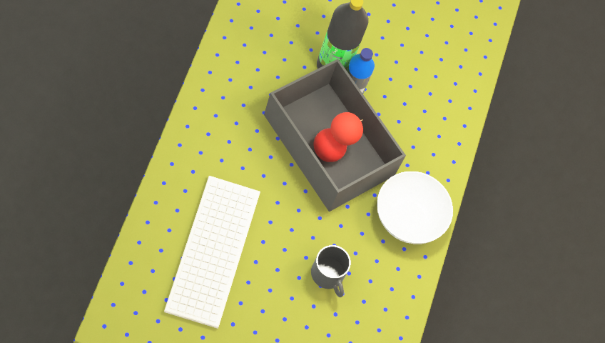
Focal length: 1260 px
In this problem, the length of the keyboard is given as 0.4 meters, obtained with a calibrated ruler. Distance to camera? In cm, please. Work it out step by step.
Physical span = 40.0 cm (your figure)
Opposite edges: (191, 319), (233, 183)
Span in pixels = sqrt((233 - 191)^2 + (319 - 183)^2) = 142 px
Distance = focal length * physical span / span in pixels = 1260 * 40.0 / 142 = 354.9 cm
